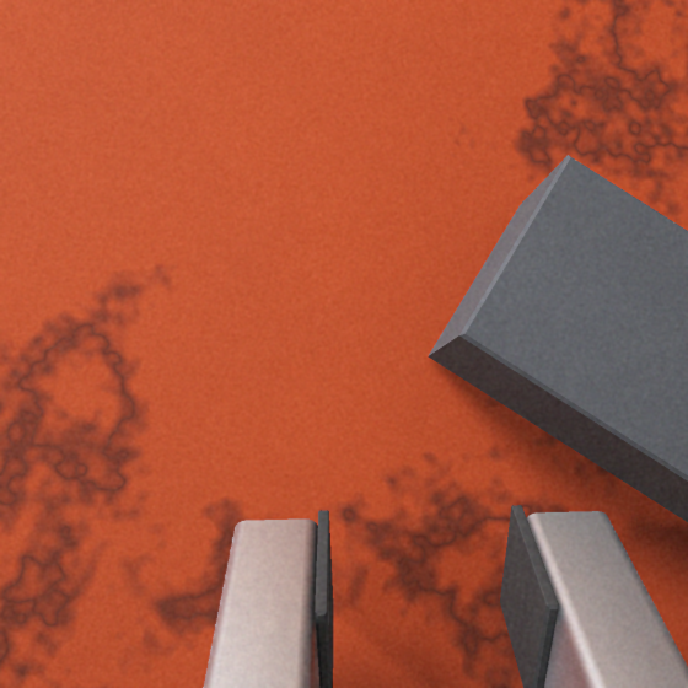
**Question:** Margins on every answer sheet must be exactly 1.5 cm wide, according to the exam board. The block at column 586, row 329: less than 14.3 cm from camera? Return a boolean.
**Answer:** True

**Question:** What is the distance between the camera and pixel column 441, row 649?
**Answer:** 11.2 cm.

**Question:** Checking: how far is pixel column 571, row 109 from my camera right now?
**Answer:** 13.2 cm.

